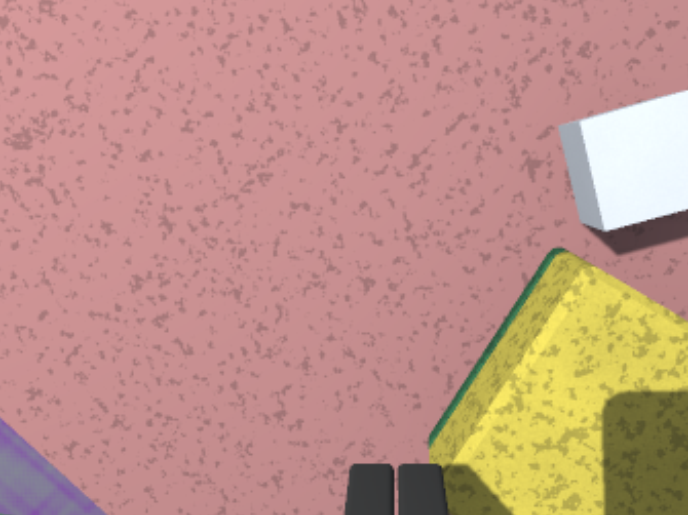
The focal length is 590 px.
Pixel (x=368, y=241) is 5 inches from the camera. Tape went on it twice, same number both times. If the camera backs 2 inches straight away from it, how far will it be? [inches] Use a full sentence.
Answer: Going by the figure you gave, it's 7 inches.
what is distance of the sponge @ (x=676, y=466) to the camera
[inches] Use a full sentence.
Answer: The z-distance from the camera to the sponge @ (x=676, y=466) is 4 inches.
